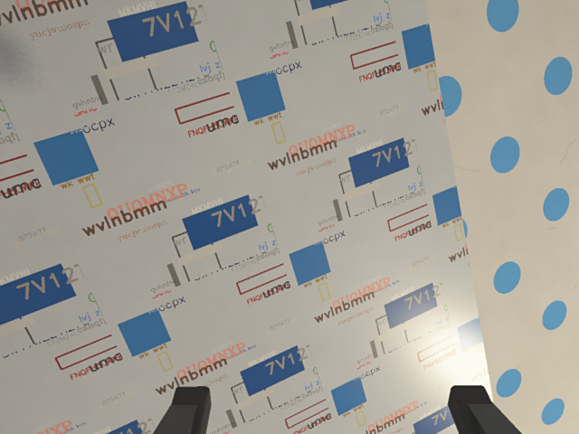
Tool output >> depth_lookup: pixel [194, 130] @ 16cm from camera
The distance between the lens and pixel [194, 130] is 16cm.
